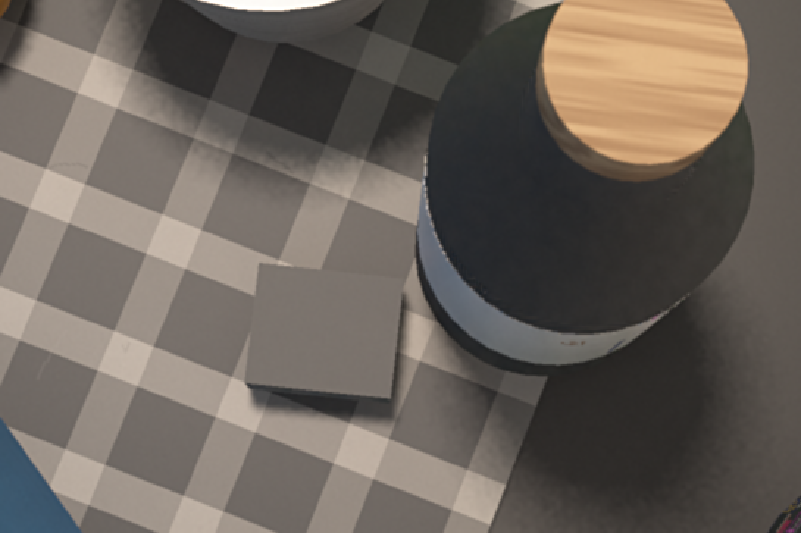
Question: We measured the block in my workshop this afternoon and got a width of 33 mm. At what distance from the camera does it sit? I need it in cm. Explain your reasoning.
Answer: Physical span = 3.3 cm (given)
Endpoints: (252, 325), (395, 341)
Apparent span = sqrt((395 - 252)^2 + (341 - 325)^2) = 144 px
Focal length: about 2530 px
Depth = focal length * physical span / apparent span = 2530 * 3.3 / 144 = 58.0 cm
